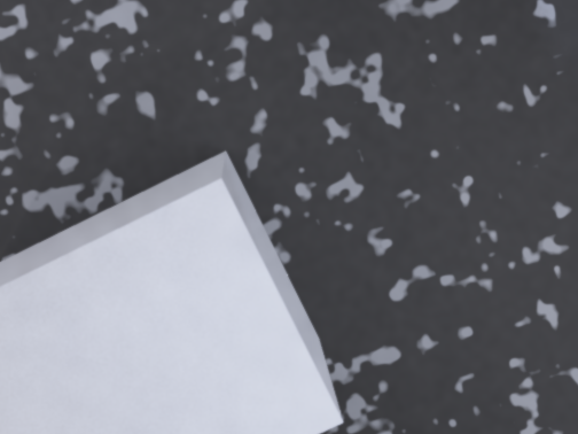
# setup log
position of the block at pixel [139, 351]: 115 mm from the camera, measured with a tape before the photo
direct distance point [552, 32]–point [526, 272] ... 40 mm
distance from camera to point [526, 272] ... 155 mm
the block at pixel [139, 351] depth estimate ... 115 mm
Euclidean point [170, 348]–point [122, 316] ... 8 mm
